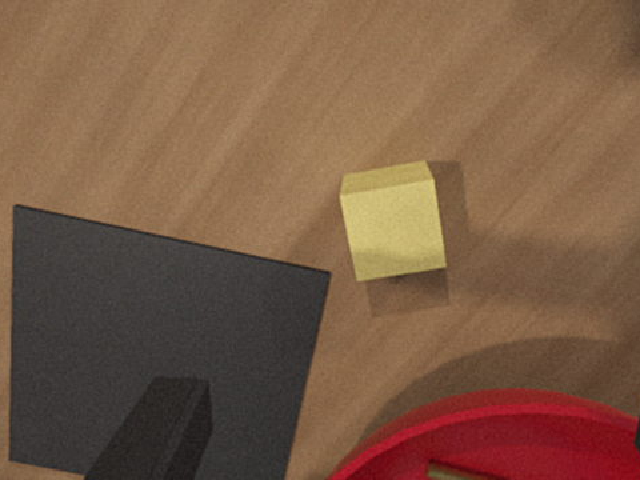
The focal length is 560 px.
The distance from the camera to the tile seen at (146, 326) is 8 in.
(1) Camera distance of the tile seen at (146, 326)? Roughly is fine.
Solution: The stated value is 8 in.
